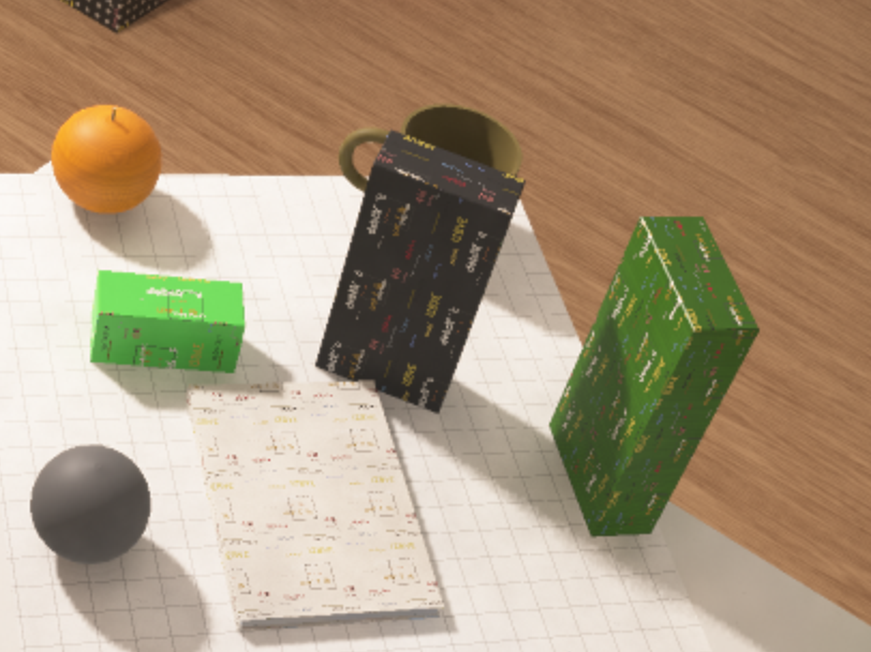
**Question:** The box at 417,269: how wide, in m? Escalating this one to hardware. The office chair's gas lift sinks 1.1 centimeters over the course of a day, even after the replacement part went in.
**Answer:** 0.084 m.

